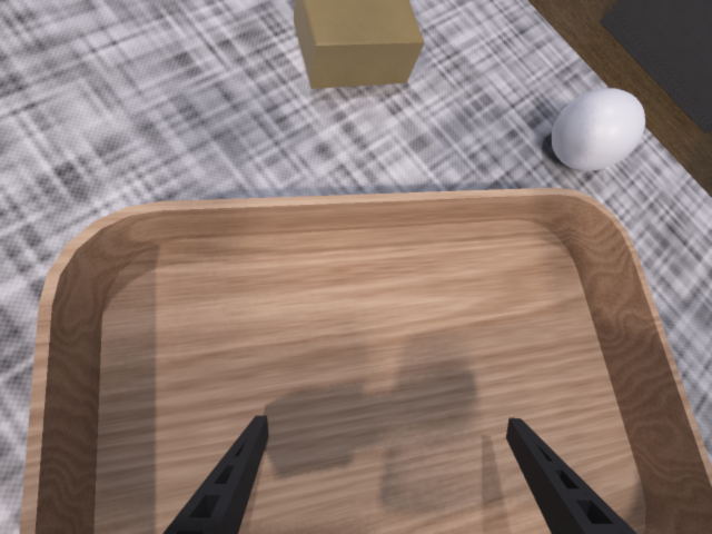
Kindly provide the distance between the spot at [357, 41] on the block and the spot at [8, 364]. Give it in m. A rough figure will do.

0.2 metres

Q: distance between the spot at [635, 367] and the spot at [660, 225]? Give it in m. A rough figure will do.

0.11 metres

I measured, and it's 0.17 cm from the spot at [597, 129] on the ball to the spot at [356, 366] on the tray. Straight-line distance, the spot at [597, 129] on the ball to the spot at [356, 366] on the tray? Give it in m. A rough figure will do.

Roughly 0.17 metres. The 0.17 cm figure must have the wrong number or unit.

